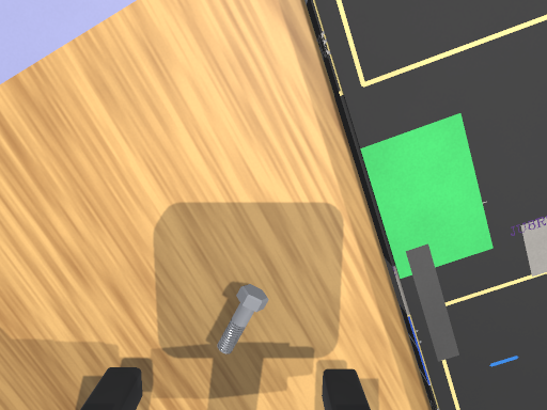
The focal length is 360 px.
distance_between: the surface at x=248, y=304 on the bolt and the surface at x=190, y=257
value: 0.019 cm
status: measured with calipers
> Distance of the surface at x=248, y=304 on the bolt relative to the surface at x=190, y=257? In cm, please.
That 0.019 cm doesn't fit this picture. I'd estimate 2.6 cm.
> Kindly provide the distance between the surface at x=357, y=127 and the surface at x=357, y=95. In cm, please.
about 0.9 cm
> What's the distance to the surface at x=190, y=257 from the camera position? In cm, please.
about 12.8 cm
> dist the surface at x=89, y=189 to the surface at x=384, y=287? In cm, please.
about 10.8 cm
